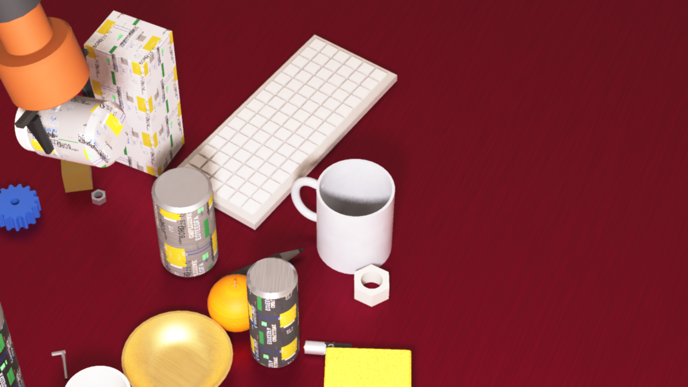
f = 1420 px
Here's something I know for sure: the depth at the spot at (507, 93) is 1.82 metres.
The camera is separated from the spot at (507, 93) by 1.82 metres.
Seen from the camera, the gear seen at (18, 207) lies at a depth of 1.66 metres.
